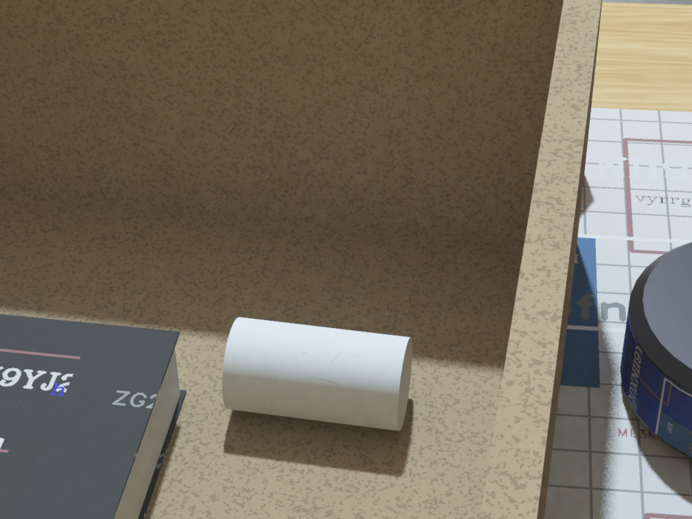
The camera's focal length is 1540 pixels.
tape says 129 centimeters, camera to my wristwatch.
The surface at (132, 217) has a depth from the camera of 57 centimeters.
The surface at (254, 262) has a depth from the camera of 55 centimeters.
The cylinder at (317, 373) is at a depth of 47 centimeters.
